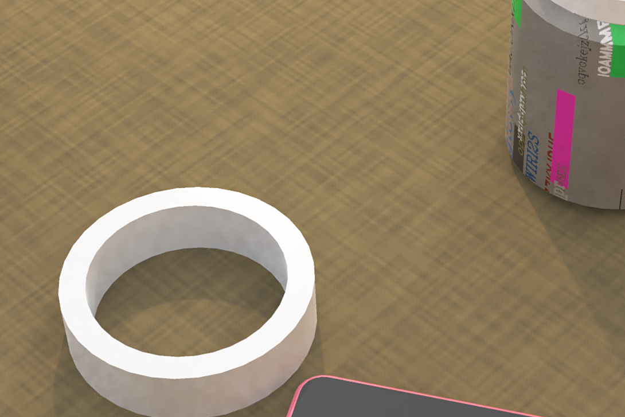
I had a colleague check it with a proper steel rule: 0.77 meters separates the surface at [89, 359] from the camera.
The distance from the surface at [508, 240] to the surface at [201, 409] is 0.171 meters.
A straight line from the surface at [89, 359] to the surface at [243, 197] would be 0.11 meters long.
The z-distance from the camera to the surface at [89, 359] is 0.77 meters.
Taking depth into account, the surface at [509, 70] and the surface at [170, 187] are 0.173 meters apart.
